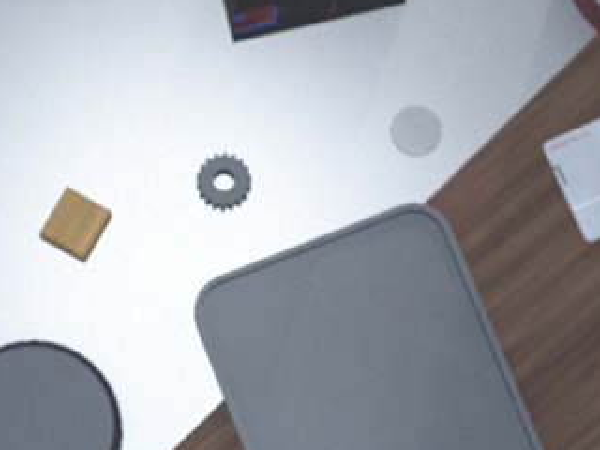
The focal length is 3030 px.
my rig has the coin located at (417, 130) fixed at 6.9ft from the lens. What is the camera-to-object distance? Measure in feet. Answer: 6.9ft
